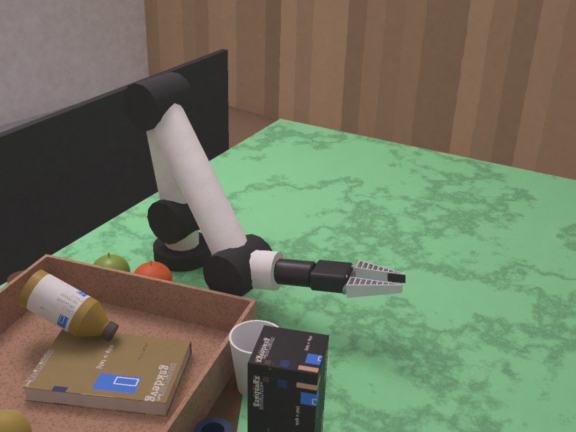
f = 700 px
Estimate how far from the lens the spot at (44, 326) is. 117.9 cm
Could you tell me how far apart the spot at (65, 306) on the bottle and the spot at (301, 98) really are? 371.6 cm
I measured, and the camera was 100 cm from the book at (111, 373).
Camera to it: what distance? 100 cm
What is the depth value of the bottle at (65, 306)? 103.6 cm
